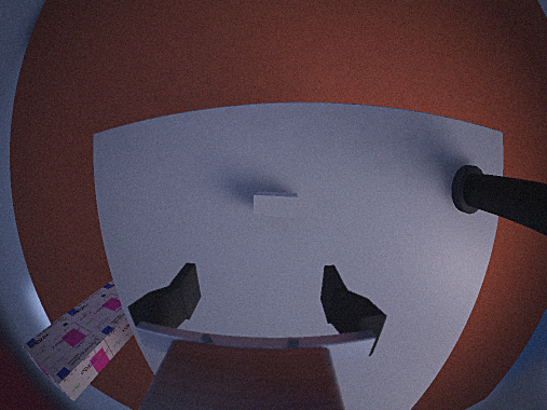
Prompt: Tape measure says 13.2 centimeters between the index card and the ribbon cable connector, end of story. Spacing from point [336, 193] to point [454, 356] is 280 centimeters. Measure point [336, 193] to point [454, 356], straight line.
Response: Straight line: 280 centimeters.

